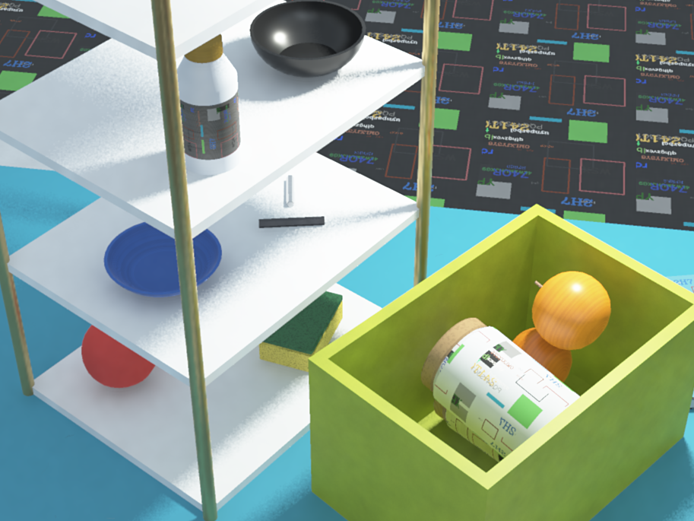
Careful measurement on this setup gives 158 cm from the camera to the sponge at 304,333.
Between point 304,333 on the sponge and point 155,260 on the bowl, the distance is 22 cm.
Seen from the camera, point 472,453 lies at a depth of 150 cm.
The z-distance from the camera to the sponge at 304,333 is 158 cm.
